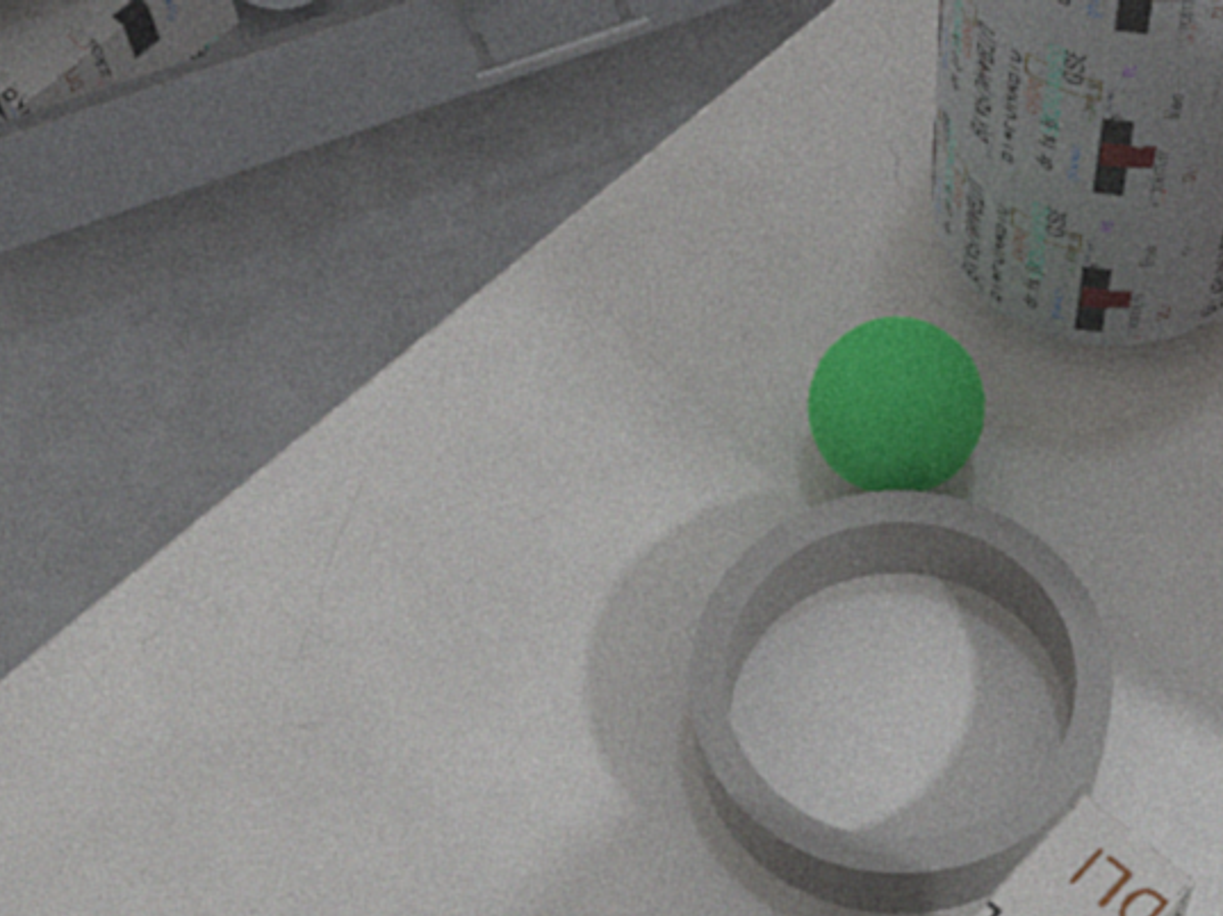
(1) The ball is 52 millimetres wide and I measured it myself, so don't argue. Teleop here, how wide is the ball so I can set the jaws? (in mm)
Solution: 52 millimetres
